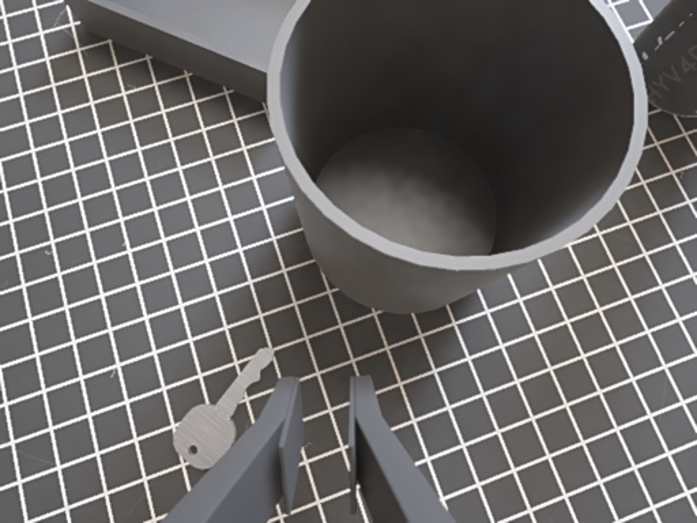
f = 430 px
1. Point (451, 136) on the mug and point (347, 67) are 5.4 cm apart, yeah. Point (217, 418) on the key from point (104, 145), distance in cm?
about 10.6 cm
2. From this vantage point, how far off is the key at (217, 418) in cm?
about 13.3 cm
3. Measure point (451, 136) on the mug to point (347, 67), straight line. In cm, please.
5.4 cm
